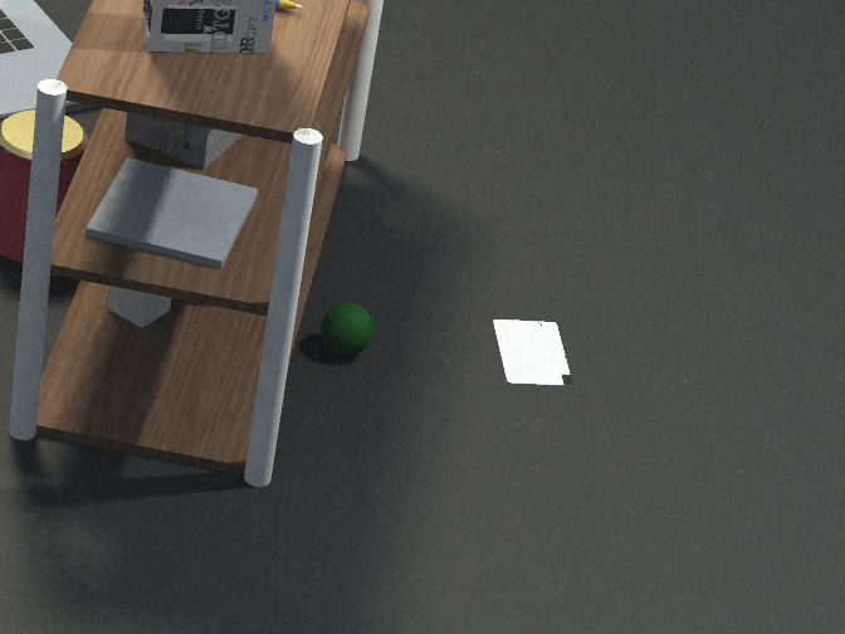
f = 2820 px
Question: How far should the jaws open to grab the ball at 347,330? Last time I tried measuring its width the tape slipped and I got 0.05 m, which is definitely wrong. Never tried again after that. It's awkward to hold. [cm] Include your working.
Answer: Depth ≈ 224.9 cm
Opposite edges: (321, 329), (372, 329)
Apparent size = 372 − 321 = 51 px
Physical size = depth × apparent size / focal length = 224.9 × 51 / 2820 = 4.1 cm
